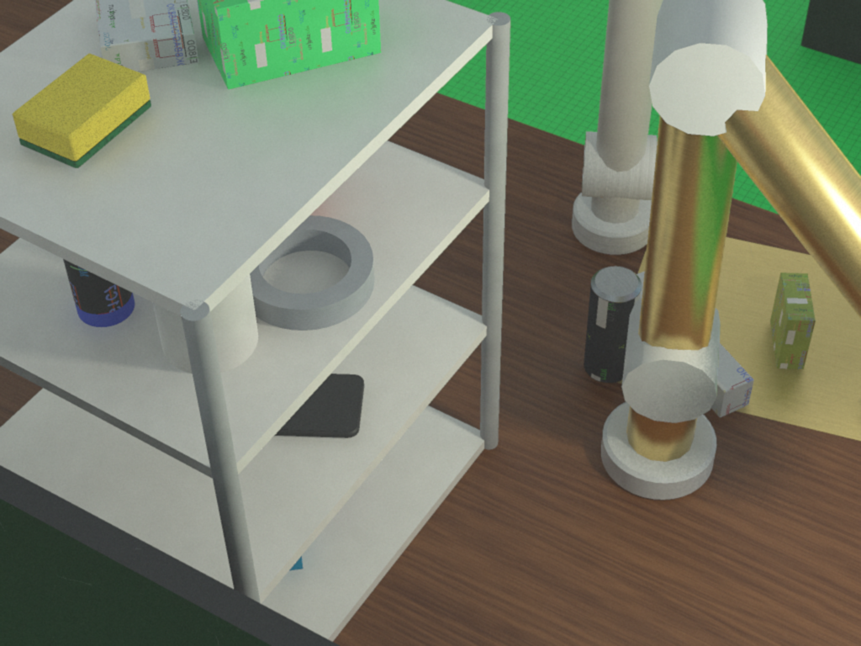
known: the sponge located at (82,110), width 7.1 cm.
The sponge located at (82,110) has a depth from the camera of 121.7 cm.
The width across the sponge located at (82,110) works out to 7.1 cm.
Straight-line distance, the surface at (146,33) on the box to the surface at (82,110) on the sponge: 11.8 cm.
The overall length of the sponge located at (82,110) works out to 10.8 cm.
